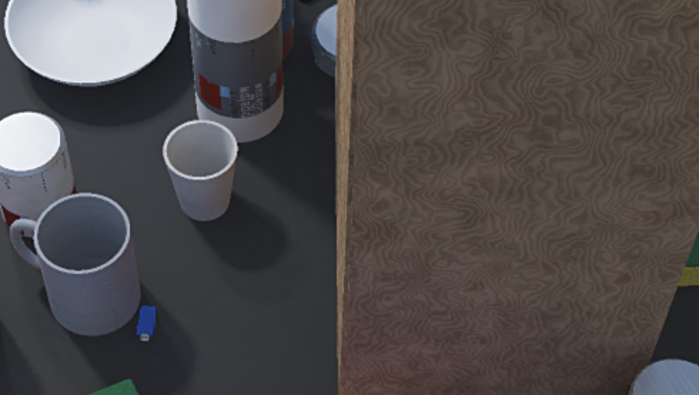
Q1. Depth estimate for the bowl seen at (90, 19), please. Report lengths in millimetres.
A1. 1661 millimetres

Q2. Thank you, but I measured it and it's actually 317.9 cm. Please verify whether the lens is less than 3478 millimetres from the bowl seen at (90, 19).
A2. Yes

